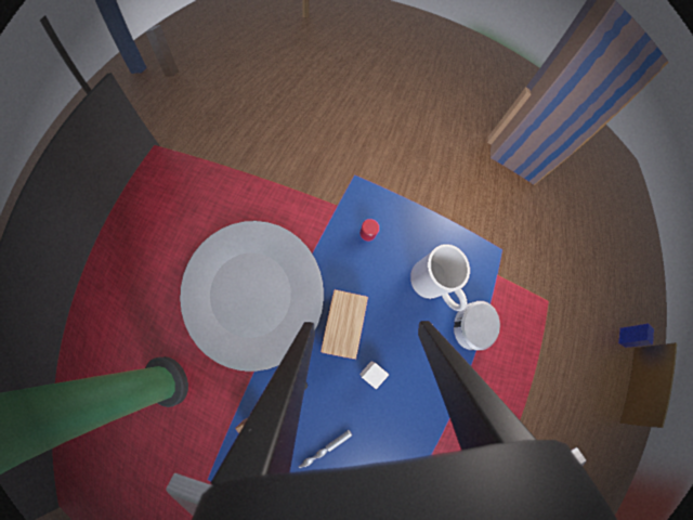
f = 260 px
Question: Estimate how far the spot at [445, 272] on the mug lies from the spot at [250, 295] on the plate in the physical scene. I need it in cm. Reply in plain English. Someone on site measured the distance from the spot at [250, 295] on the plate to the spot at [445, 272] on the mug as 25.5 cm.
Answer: It's 25.5 cm.

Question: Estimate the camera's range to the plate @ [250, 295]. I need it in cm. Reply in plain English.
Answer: 29.9 cm from the camera.

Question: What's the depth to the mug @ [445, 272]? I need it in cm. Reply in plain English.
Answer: It's 32.9 cm away.

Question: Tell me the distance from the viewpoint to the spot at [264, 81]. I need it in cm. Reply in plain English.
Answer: The camera is 119.9 cm from the spot at [264, 81].

